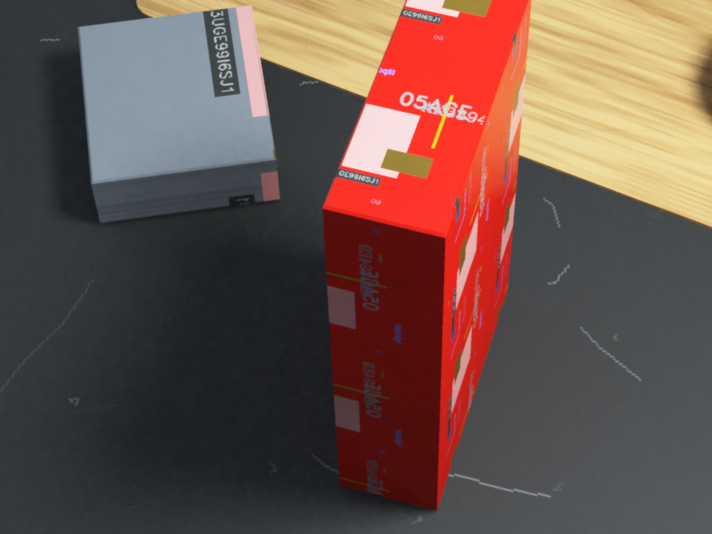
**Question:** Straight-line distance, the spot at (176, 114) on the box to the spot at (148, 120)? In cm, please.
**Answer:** about 1 centimeter

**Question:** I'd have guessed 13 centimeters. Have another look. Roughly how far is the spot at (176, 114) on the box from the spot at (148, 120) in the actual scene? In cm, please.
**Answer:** about 1 centimeter

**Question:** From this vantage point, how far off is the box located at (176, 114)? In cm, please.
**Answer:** about 72 centimeters

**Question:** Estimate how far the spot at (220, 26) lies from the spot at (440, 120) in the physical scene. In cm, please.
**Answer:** about 23 centimeters

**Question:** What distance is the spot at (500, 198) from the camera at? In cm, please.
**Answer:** about 61 centimeters

